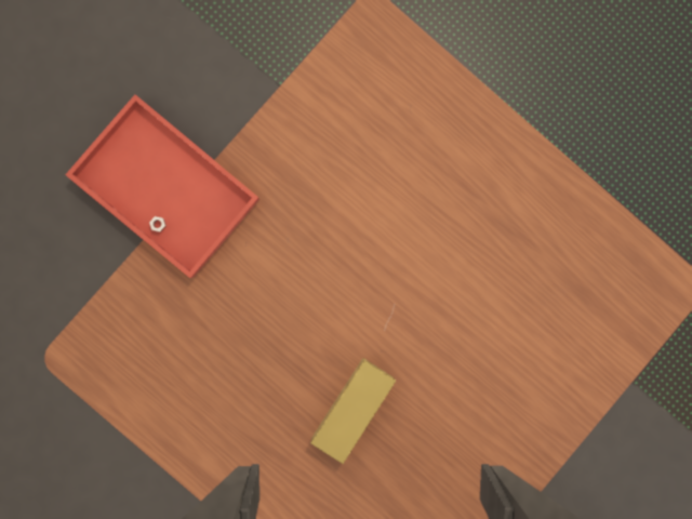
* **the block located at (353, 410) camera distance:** 43 cm
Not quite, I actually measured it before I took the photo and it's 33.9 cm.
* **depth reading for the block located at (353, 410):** 33.9 cm
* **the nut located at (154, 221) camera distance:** 34.3 cm
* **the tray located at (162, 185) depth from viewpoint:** 34.8 cm
